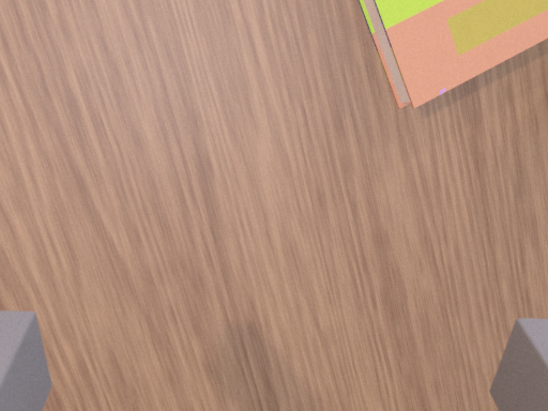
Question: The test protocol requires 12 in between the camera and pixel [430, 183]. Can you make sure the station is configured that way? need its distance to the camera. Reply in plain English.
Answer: About 9.1 in from the camera.

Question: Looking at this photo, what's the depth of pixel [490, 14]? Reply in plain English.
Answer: Maybe 8.4 in.

